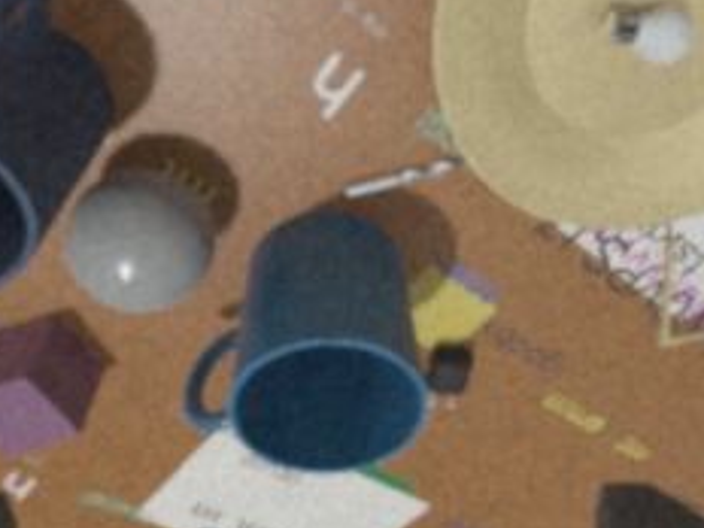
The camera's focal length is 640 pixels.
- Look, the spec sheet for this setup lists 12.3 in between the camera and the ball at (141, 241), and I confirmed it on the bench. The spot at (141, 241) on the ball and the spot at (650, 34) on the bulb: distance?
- ~10.5 in.
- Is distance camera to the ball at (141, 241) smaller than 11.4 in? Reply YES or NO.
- NO.
